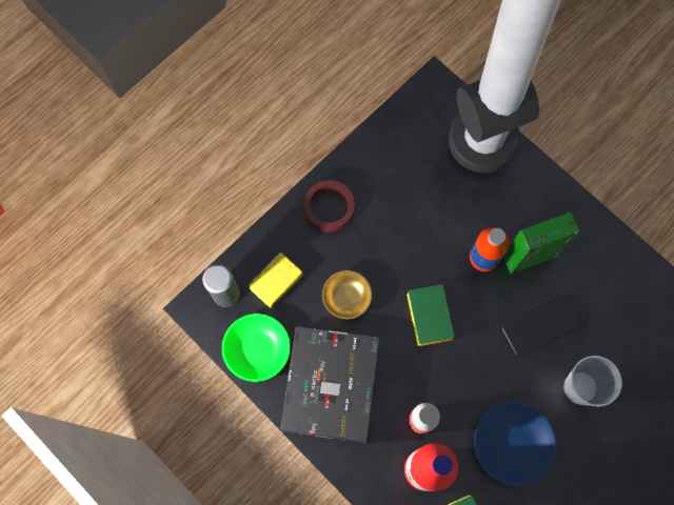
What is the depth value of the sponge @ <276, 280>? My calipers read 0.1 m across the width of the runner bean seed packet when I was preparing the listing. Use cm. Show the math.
Real size ~ 6.1 cm
Opposite edges: (264, 268), (287, 291)
Size in pixels = sqrt((287 - 264)**2 + (291 - 268)**2) = 33 px
Focal length ~ 880 px
Distance from the camera = focal length * real size / size in pixels = 880 * 6.1 / 33 = 162.7 cm
